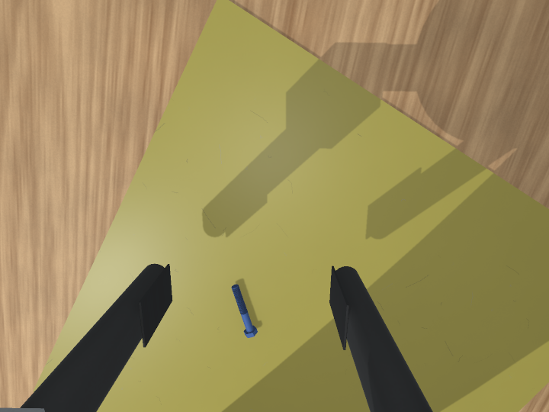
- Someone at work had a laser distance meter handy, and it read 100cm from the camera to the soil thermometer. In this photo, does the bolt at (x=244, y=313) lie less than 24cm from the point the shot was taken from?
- Yes.
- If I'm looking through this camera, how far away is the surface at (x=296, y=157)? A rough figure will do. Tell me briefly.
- Around 18cm.
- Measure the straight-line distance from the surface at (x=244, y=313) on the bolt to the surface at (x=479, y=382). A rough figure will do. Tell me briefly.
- Around 18cm.
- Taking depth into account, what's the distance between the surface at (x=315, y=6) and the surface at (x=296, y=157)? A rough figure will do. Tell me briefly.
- About 8cm.
